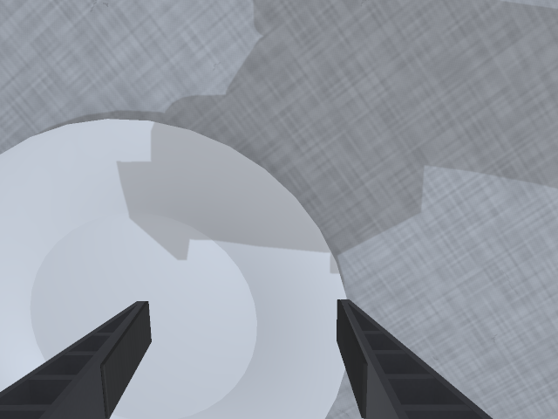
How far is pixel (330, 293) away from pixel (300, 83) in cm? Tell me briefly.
9.6 centimetres
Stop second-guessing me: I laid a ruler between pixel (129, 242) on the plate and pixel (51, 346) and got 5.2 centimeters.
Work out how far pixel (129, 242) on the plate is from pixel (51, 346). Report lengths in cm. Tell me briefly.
5.2 centimetres, as you mentioned.
